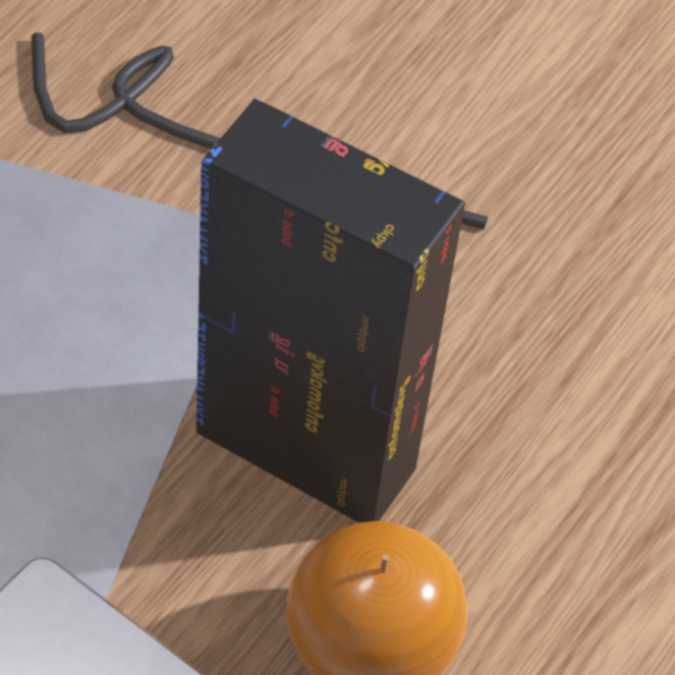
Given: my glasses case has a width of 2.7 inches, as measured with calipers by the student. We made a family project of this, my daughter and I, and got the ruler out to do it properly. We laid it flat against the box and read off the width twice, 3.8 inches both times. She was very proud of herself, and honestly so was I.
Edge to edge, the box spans 3.8 inches.
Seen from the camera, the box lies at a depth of 31.5 inches.
